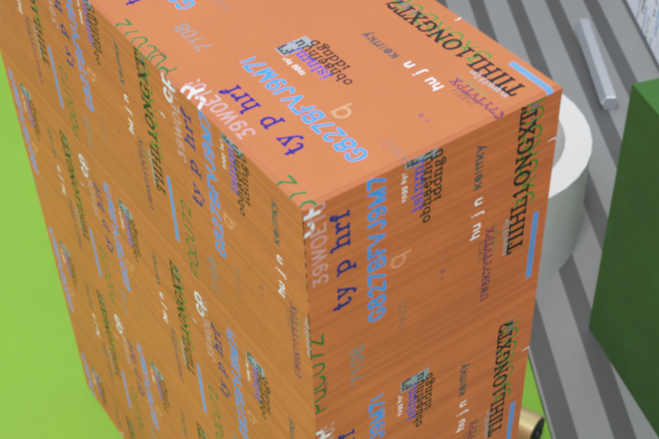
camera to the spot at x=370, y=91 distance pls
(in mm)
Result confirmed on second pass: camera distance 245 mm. 245
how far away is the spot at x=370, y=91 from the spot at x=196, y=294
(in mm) 84
